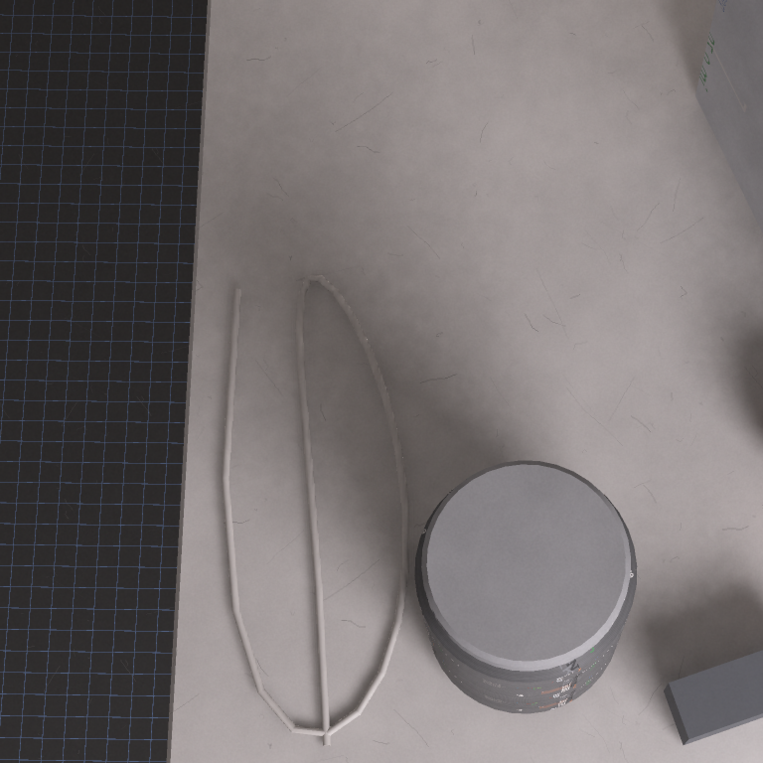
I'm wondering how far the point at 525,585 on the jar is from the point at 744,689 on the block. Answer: 5.7 in
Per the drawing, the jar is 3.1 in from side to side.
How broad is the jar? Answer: 3.1 in
